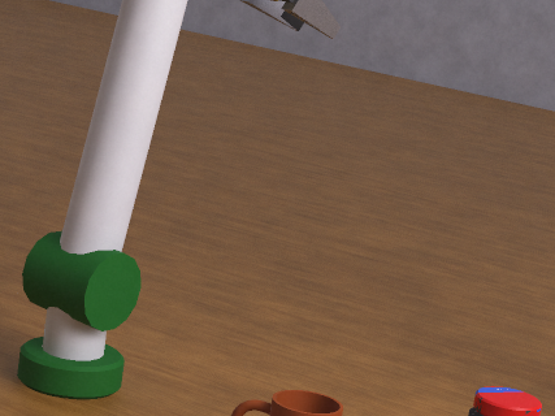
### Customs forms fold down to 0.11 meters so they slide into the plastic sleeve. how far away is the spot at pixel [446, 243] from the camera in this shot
2.64 meters

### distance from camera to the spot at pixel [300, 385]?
1.79 meters

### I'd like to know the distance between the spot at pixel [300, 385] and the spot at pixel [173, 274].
0.43 meters

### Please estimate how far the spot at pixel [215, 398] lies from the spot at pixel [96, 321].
0.16 meters

